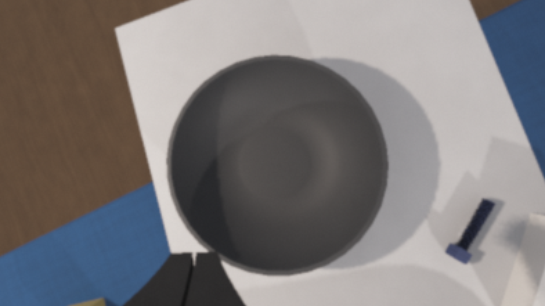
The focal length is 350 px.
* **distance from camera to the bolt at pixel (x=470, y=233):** 23.6cm
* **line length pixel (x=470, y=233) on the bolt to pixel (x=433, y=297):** 4.8cm
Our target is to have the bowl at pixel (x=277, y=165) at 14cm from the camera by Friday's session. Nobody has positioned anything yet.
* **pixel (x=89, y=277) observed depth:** 25.6cm
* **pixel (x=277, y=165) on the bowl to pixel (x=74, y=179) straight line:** 115.7cm
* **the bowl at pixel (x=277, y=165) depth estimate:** 24.9cm
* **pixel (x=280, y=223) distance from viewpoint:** 24.3cm
